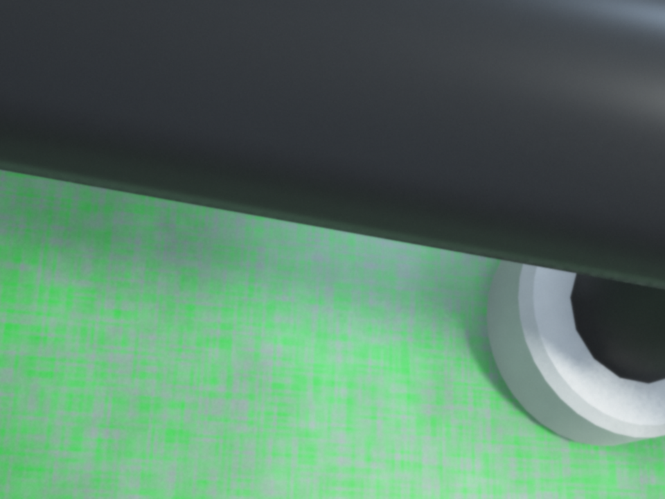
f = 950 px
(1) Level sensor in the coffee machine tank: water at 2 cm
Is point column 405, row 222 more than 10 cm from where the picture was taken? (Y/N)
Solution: Y
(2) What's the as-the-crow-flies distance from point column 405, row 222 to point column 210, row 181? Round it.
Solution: 3 cm
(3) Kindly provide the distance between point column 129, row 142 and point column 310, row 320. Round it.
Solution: 23 cm
